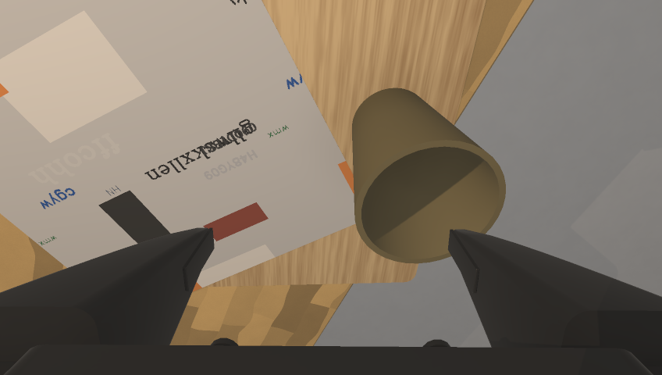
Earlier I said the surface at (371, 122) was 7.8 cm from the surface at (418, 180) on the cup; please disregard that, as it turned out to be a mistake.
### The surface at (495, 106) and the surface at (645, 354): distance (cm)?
Approximately 101.1 cm

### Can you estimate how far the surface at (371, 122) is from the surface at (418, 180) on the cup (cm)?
Approximately 5.2 cm

